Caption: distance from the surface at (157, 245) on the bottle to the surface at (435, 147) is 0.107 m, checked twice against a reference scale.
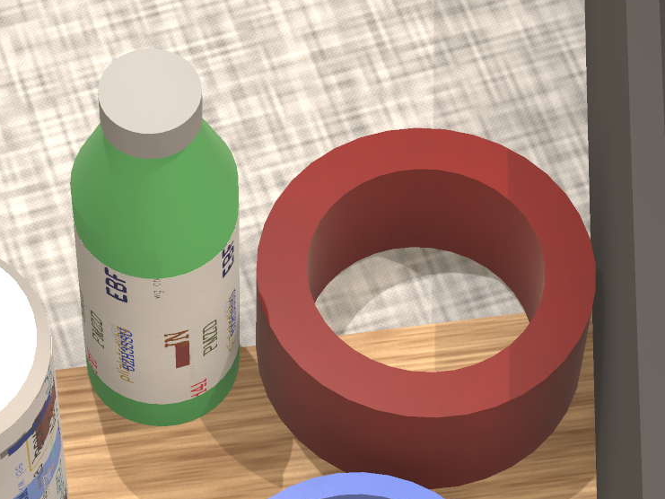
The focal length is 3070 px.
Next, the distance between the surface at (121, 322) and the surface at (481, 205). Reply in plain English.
0.108 m
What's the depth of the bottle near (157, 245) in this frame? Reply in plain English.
0.735 m.
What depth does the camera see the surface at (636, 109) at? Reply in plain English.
The depth is 0.749 m.
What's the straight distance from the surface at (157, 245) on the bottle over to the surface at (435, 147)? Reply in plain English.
No need to estimate: it's 0.107 m.
